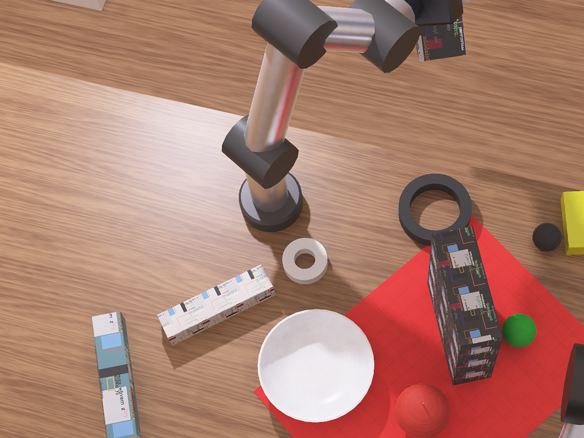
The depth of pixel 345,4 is 2.8 m.
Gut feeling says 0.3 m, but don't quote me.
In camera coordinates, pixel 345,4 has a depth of 2.8 m.
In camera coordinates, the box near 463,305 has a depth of 1.6 m.
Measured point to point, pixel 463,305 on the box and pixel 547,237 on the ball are 0.3 m apart.
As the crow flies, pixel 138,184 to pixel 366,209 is 0.4 m.
